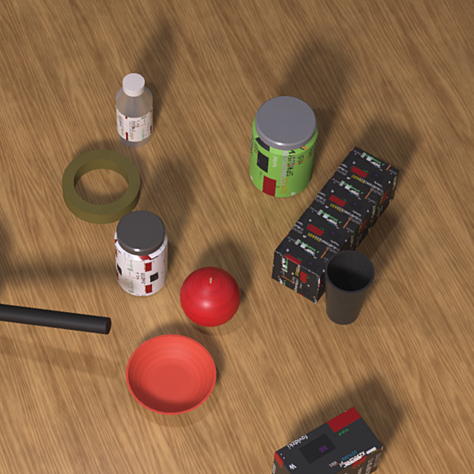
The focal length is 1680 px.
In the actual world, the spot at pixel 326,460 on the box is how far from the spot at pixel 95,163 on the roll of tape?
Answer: approx. 0.57 m
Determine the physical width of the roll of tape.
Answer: approx. 0.11 m
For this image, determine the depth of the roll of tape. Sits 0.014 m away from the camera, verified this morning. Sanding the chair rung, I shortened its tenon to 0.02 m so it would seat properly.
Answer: About 2.34 m, going by the photo. Is 0.014 m a typo?
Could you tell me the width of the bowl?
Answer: approx. 0.12 m
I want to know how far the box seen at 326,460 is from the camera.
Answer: approx. 2.06 m
